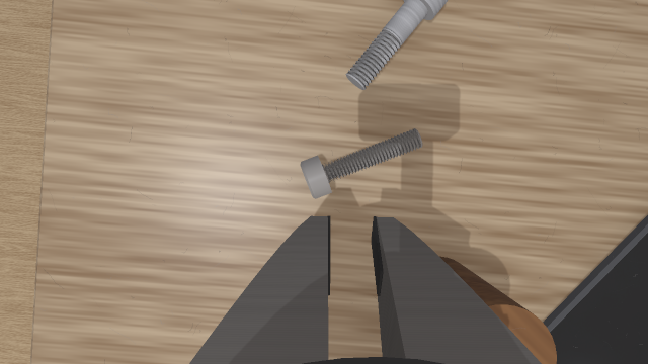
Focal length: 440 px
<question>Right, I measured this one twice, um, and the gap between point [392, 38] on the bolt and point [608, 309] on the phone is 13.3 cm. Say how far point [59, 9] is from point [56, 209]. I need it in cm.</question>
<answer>7.5 cm</answer>
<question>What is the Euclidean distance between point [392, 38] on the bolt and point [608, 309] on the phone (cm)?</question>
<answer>13.3 cm</answer>
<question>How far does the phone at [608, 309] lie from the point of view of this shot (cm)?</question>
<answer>16.9 cm</answer>
